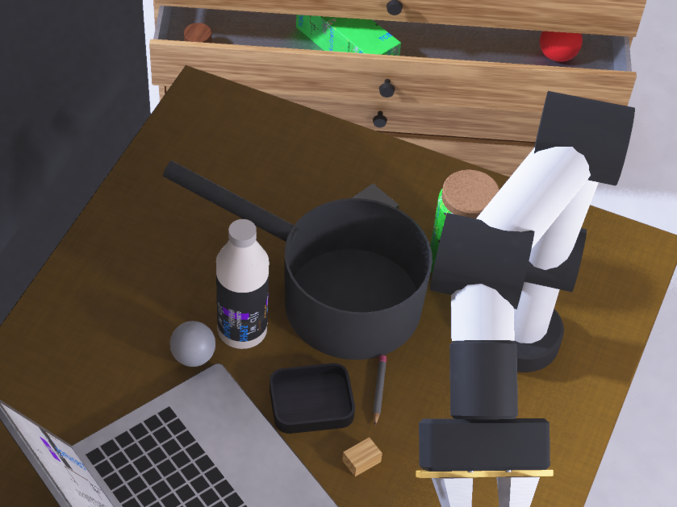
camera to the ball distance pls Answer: Estimated at 164 cm.
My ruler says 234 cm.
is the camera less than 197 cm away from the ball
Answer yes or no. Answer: no
